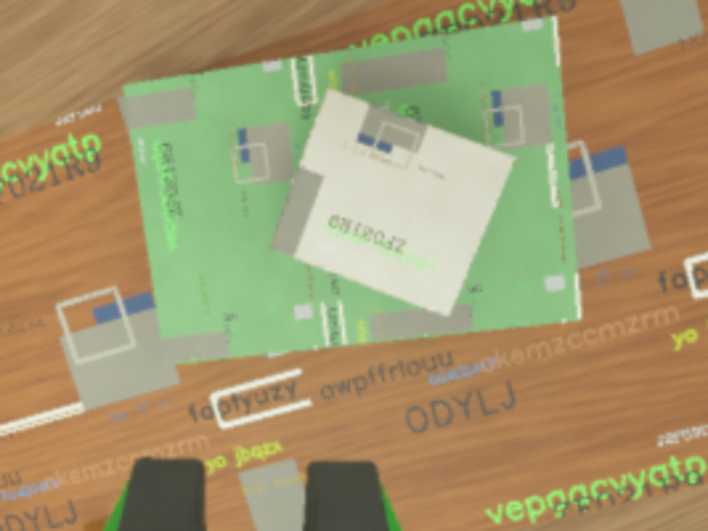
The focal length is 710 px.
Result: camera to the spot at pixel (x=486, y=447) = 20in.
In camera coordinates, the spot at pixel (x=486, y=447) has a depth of 20in.
